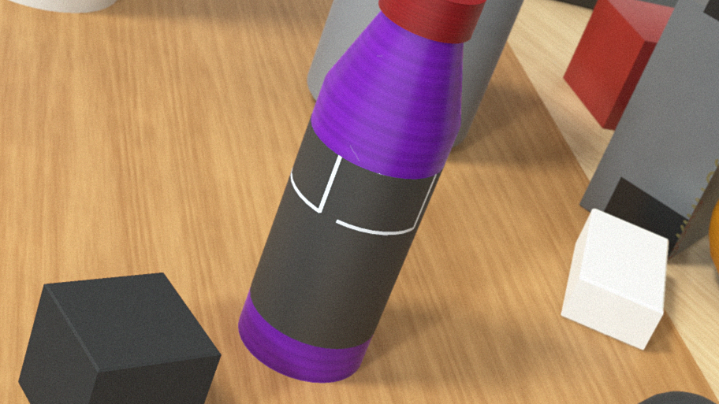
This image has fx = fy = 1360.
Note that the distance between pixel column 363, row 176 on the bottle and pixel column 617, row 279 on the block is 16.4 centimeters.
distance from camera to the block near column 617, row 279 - 53.4 centimeters
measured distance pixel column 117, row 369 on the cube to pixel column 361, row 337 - 10.5 centimeters
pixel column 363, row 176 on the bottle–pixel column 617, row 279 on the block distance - 16.4 centimeters
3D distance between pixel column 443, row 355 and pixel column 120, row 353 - 15.1 centimeters
